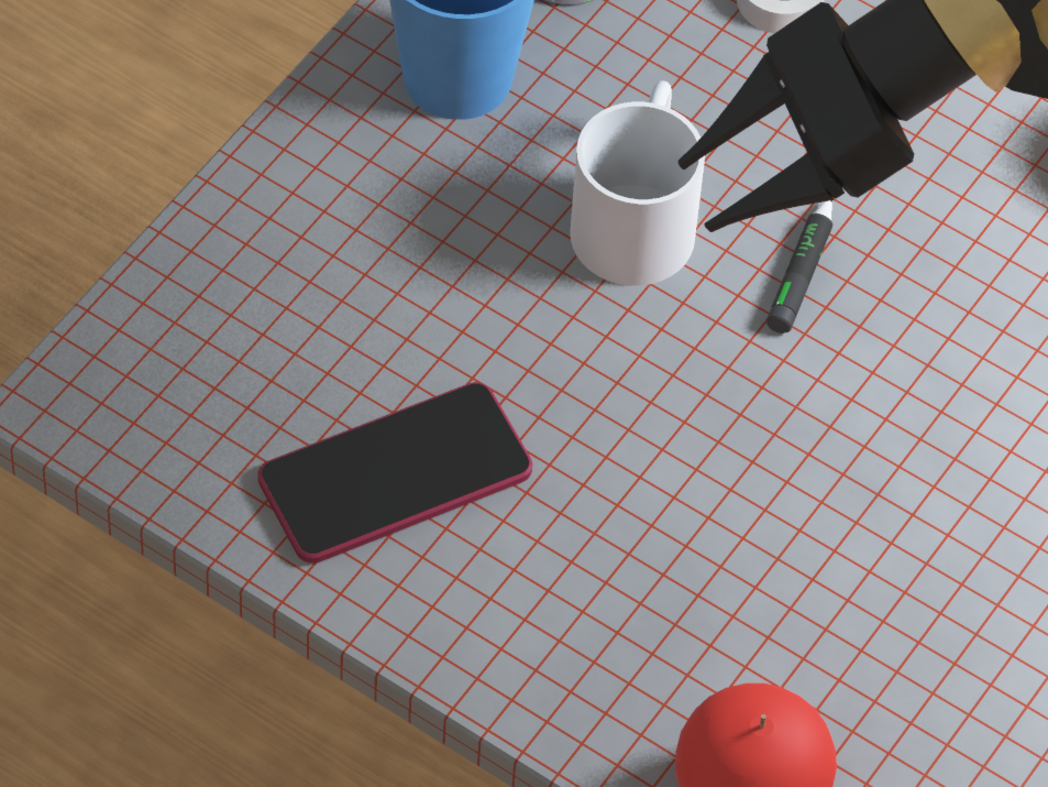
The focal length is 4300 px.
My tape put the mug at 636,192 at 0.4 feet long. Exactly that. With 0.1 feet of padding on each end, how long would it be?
0.6 feet

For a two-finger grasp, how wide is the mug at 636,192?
0.3 feet

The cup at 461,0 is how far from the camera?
9.8 feet

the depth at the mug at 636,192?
9.6 feet

